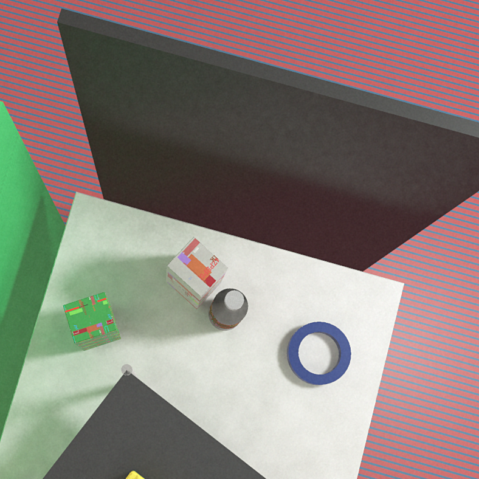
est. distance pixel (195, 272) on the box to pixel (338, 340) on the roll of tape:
0.32 meters
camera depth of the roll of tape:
1.75 meters
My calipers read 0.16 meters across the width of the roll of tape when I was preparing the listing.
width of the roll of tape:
0.16 meters
